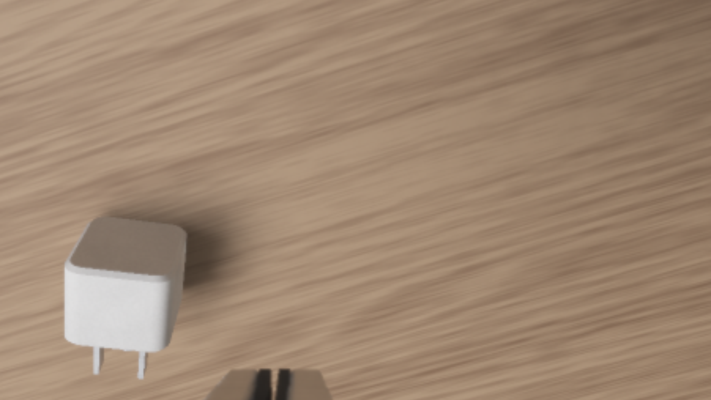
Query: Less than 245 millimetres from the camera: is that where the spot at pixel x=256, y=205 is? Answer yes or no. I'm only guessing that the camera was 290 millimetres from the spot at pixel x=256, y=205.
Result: yes
